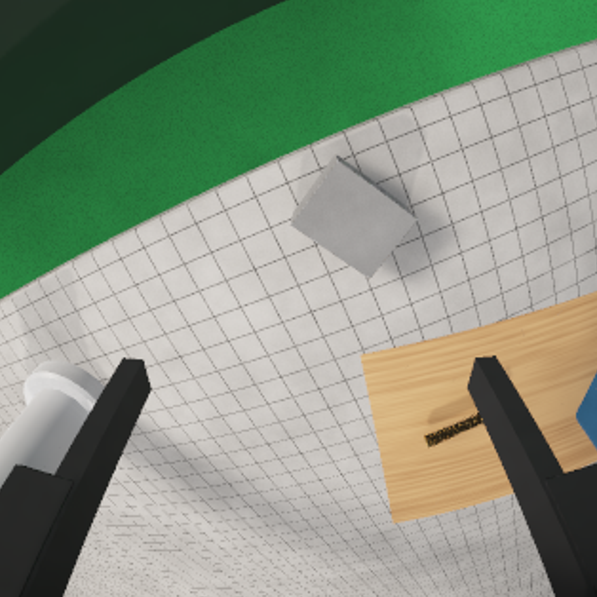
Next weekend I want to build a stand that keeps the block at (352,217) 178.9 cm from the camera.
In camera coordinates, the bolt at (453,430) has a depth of 27.6 cm.
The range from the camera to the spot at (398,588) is 44.8 cm.
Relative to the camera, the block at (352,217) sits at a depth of 19.4 cm.
